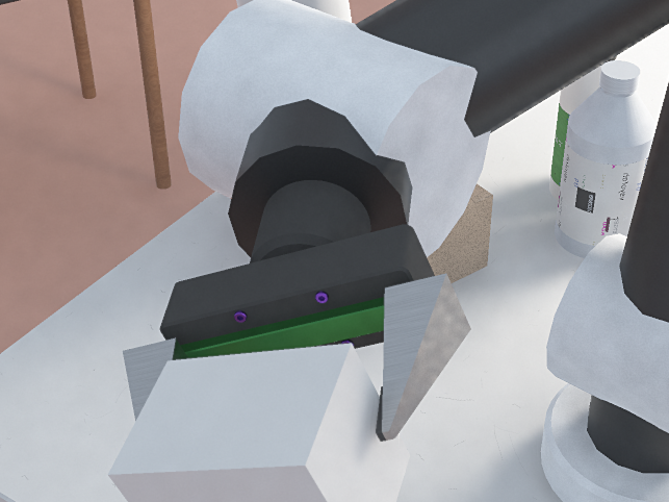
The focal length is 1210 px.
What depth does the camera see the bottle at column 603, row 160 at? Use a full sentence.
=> The camera is separated from the bottle at column 603, row 160 by 94.1 centimeters.
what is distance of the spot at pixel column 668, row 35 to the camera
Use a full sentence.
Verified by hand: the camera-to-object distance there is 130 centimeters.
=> Measured from the camera, the spot at pixel column 668, row 35 is 130 centimeters away.
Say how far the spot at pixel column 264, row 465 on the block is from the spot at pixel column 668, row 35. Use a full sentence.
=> A string stretched from the spot at pixel column 264, row 465 on the block to the spot at pixel column 668, row 35 would measure 105.2 centimeters.
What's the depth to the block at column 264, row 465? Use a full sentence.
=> The block at column 264, row 465 has a depth from the camera of 36.6 centimeters.
